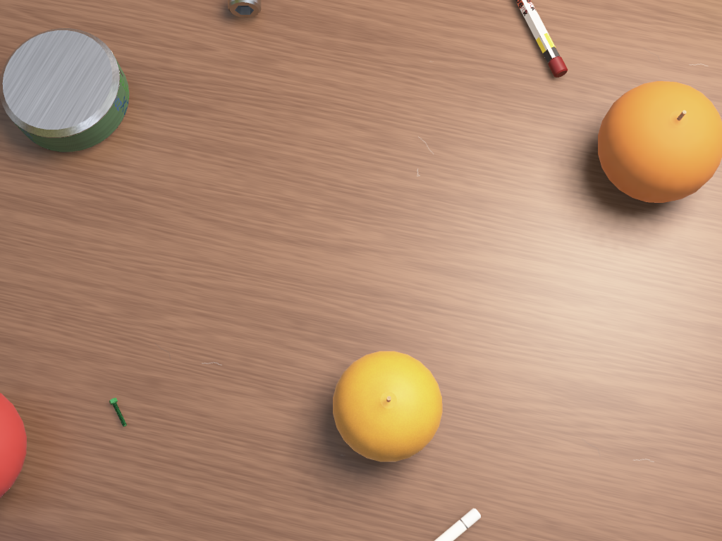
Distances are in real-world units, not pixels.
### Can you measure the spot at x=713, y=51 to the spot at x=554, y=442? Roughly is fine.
13 in

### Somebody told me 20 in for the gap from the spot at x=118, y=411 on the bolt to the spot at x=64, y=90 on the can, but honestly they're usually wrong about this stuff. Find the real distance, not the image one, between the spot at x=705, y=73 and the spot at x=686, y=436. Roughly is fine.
11 in

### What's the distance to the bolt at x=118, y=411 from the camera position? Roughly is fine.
23 in

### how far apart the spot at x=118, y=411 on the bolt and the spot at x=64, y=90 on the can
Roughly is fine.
9 in

